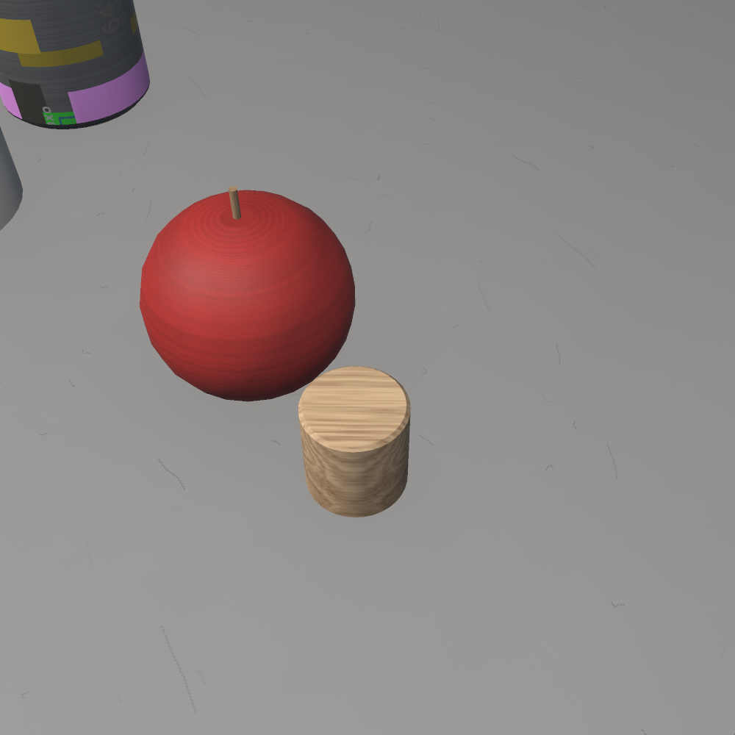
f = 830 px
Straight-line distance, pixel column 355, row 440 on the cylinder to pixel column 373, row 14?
349 millimeters

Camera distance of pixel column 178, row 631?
231 millimeters

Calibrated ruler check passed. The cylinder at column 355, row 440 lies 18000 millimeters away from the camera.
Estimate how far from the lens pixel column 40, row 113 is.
399 millimeters

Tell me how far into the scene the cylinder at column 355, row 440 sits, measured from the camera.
It looks closer to 231 millimeters, so I'd double-check that 18000 millimeters.

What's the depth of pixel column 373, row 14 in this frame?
493 millimeters

